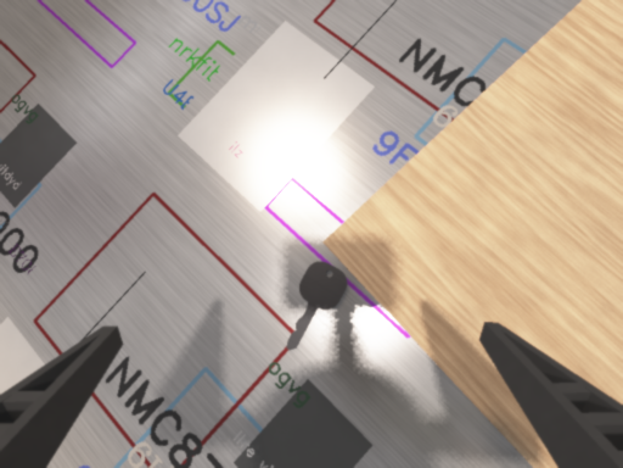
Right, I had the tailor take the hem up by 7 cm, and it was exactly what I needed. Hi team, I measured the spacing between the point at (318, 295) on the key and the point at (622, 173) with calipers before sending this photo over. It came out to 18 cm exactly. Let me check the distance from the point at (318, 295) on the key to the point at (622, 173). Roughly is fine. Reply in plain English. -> The distance from the point at (318, 295) on the key to the point at (622, 173) is 18 cm.
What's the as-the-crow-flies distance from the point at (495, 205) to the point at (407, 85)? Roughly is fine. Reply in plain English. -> Taking depth into account, the point at (495, 205) and the point at (407, 85) are 9 cm apart.
